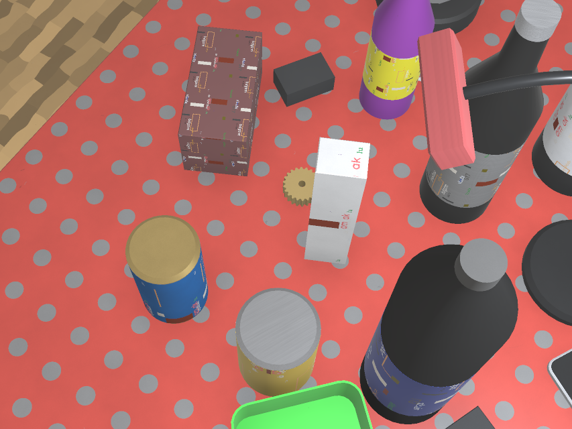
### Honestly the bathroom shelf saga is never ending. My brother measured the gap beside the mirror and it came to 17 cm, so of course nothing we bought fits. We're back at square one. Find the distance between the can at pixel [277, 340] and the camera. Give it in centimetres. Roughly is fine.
69 cm

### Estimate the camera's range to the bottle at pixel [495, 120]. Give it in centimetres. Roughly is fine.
69 cm

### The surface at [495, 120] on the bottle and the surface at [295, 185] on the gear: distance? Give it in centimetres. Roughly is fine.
25 cm

